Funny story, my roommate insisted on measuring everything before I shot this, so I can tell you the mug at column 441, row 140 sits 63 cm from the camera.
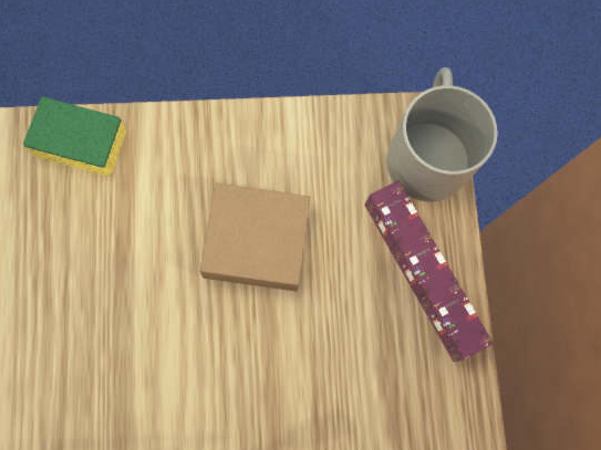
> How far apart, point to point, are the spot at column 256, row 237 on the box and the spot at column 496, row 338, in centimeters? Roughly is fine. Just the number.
77
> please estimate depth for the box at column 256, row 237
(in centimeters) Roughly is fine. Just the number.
57
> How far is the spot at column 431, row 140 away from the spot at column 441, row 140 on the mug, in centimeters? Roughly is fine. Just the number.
1
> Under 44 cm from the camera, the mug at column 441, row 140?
No.
